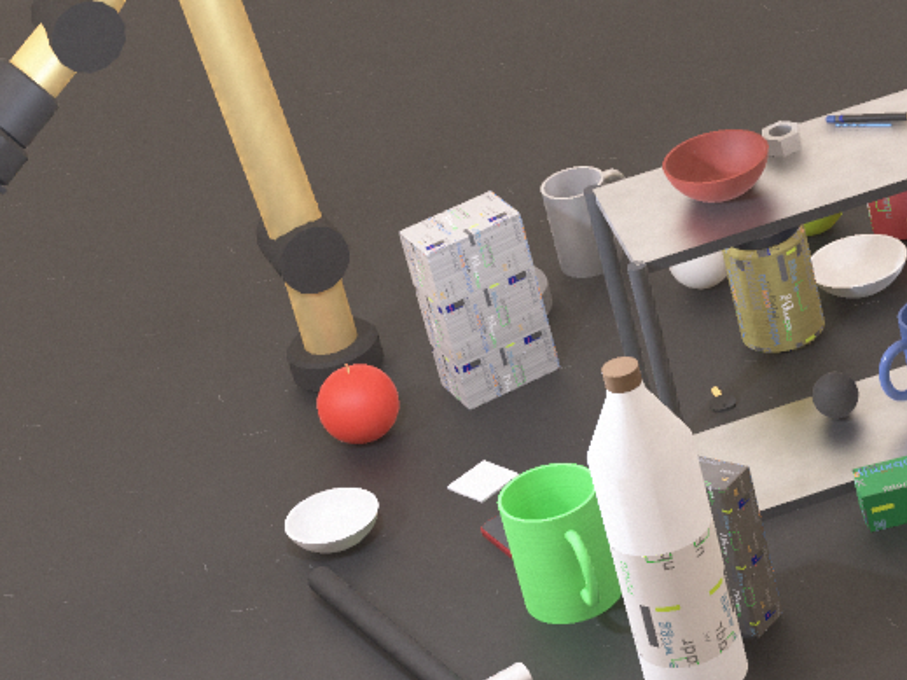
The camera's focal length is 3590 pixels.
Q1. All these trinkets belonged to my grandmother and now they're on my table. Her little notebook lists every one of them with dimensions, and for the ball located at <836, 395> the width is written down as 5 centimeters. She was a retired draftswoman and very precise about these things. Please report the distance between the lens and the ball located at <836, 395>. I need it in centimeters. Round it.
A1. About 411 centimeters

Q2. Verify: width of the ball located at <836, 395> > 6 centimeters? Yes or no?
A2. No

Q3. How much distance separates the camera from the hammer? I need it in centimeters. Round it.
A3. About 389 centimeters

